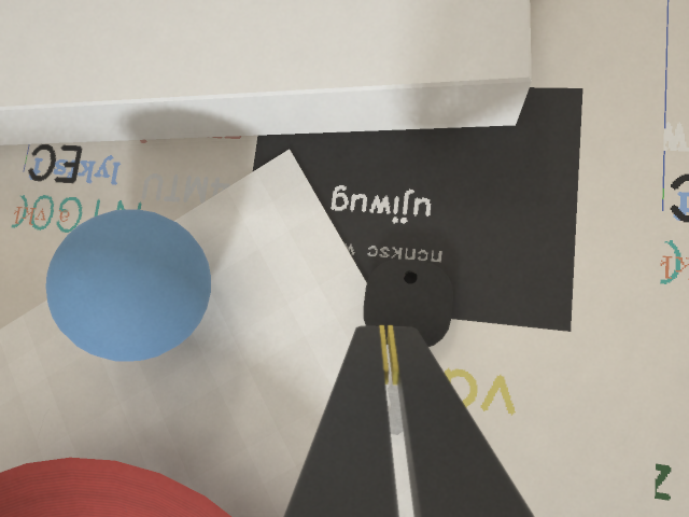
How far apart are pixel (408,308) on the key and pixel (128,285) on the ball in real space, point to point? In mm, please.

75 millimetres

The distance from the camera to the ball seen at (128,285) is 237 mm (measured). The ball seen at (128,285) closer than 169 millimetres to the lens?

no

